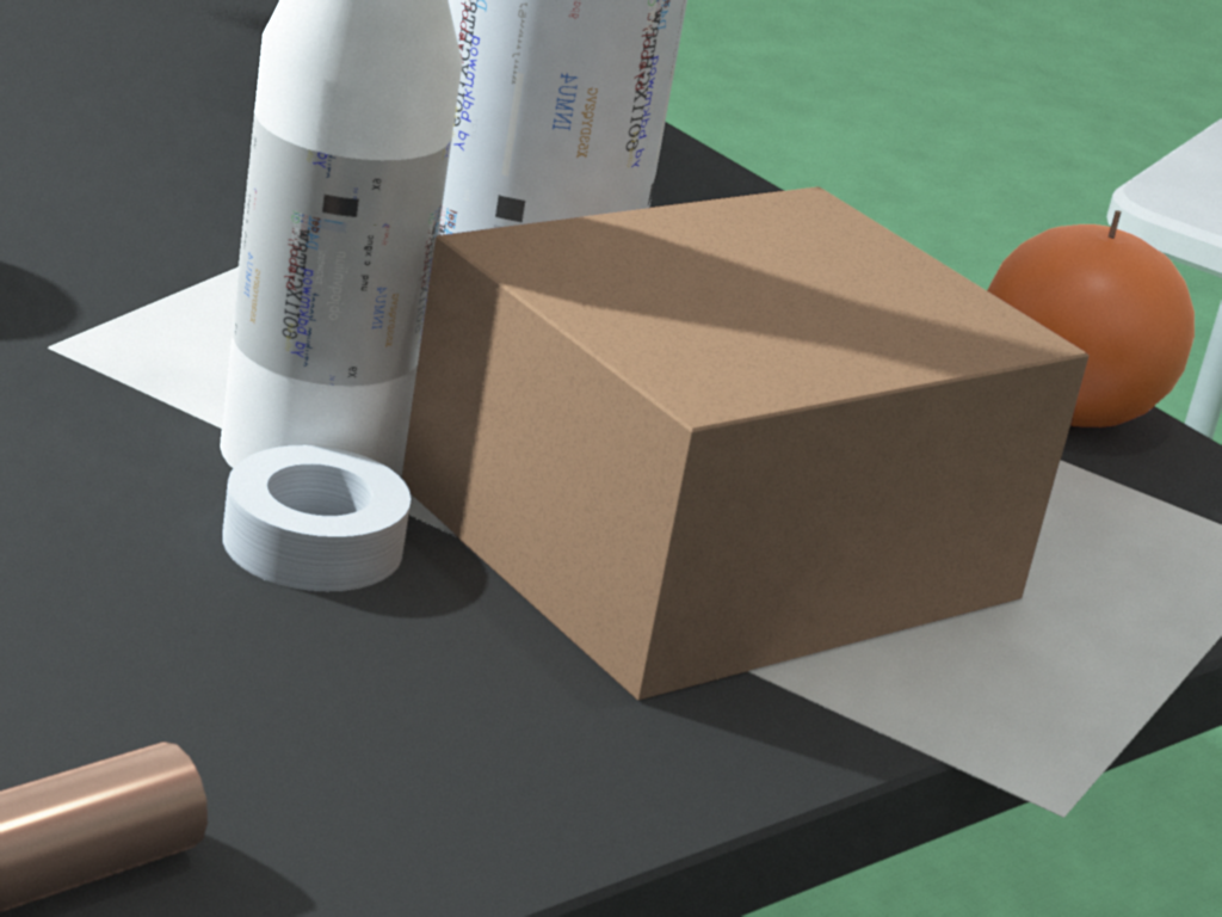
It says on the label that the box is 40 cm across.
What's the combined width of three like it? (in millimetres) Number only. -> 1200
